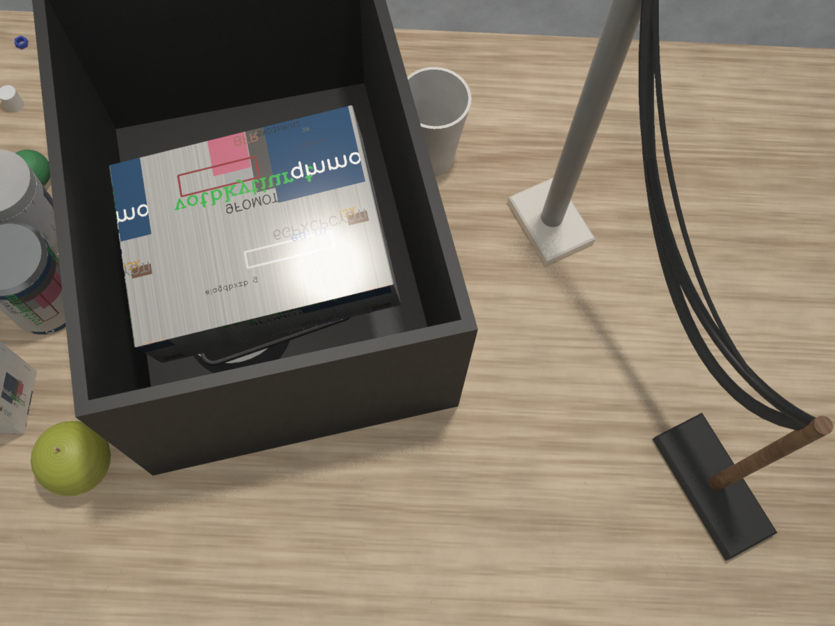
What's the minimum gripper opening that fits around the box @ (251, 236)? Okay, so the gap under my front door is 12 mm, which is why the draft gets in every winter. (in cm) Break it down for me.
Distance from the camera ≈ 73.0 cm
Edges: (123, 266), (377, 205)
Size in the image = √((377 − 123)² + (266 − 205)²) = 261 px
Focal length ≈ 890 px
Real size = distance from the camera × size in the image ÷ focal length = 73.0 × 261 ÷ 890 = 21.4 cm
